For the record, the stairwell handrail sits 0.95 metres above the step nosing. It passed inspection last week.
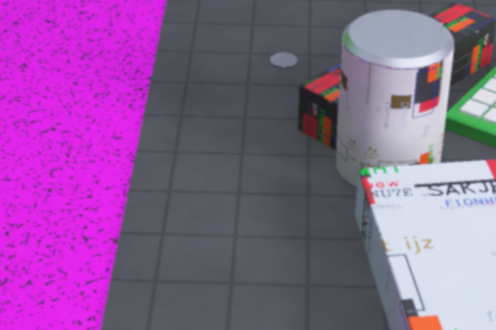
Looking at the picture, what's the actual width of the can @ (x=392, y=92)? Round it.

0.07 metres

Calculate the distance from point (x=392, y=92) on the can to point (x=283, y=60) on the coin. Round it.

0.21 metres

